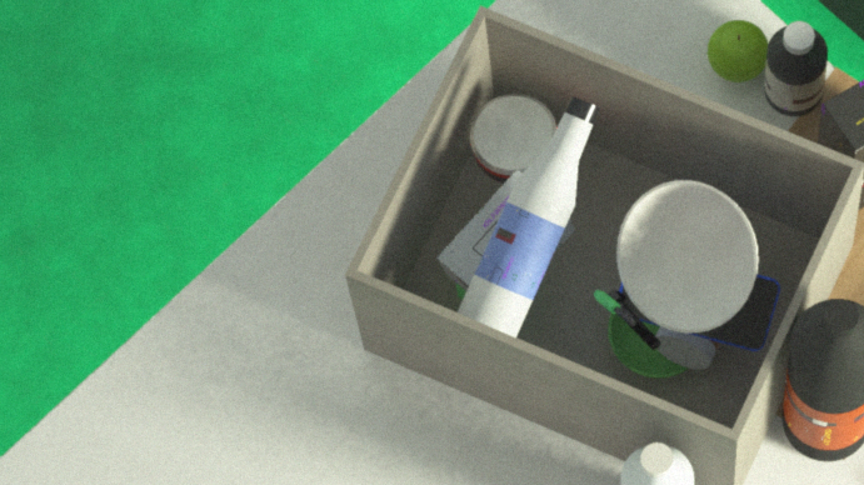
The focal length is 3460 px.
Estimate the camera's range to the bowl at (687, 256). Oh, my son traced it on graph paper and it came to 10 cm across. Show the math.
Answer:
True size = 10.0 cm (given)
Edges: (617, 256), (757, 256)
Size in the image = 757 - 617 = 140 px
Distance from the camera = focal length × true size / size in the image = 3460 × 10.0 / 140 = 247.1 cm
